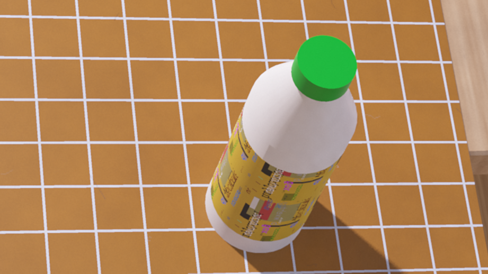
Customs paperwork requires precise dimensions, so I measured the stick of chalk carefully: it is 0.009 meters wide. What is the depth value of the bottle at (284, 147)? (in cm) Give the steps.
Physical size: about 5.5 cm
Endpoints: (238, 118), (335, 167)
Apparent size = sqrt((335 - 238)^2 + (167 - 118)^2) = 109 px
Focal length: about 1970 px
Distance = focal length * physical size / apparent size = 1970 * 5.5 / 109 = 99.4 cm
